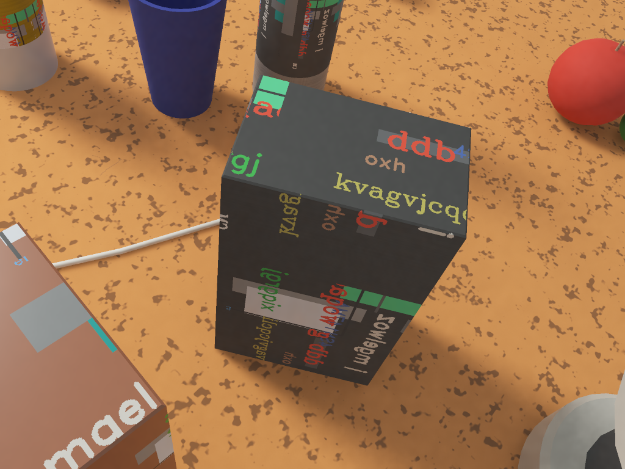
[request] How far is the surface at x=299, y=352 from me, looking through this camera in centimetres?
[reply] 33.8 cm or so.
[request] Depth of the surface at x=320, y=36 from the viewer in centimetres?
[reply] Around 42.1 cm.
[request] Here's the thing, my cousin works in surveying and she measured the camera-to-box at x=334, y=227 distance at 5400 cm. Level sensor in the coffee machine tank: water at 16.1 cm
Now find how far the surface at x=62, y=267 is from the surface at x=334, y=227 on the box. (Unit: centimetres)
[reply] About 21.8 cm apart.
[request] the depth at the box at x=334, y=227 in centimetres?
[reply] 5400 cm can't be right. It looks like about 23.5 cm.
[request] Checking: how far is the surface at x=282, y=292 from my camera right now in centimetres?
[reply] Close to 28.5 cm.
